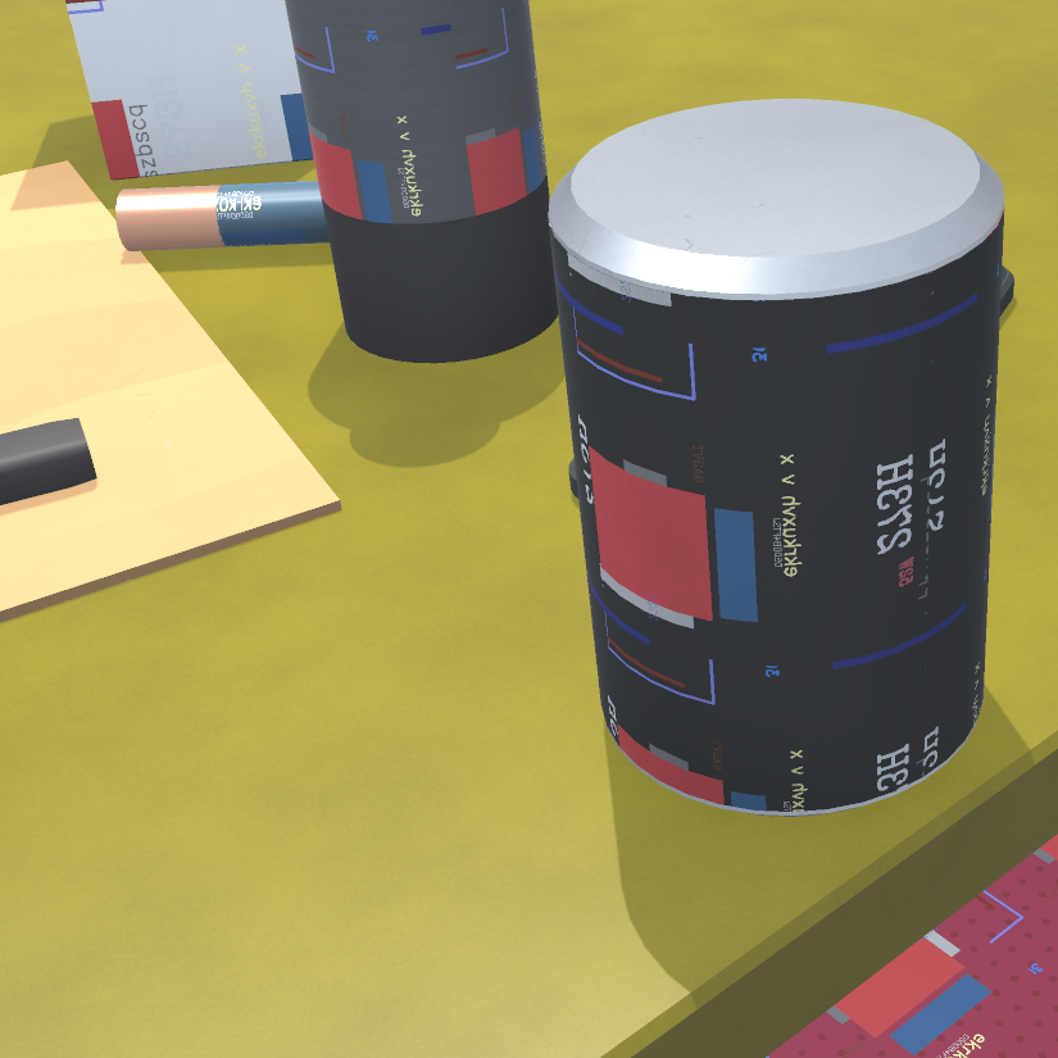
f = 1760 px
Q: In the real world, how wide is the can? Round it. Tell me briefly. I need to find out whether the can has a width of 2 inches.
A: Somewhere near 3 inches.
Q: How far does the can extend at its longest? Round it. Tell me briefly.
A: Maybe 5 inches.
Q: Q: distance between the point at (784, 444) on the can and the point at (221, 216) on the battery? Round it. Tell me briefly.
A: I'd say 12 inches.
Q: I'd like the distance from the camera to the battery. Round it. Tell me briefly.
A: Looks like 20 inches.
